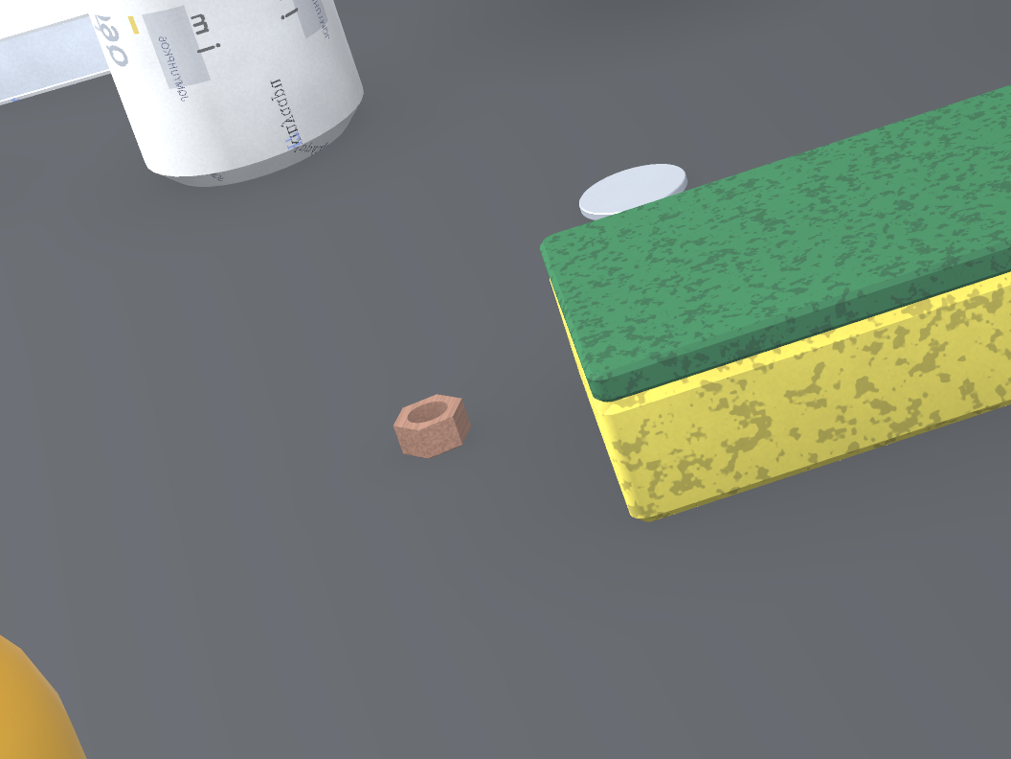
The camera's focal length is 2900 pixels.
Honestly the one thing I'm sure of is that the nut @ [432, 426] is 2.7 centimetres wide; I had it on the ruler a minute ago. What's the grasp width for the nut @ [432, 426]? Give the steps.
Physical span ≈ 2.7 cm (from the question)
Answer: 2.7 cm
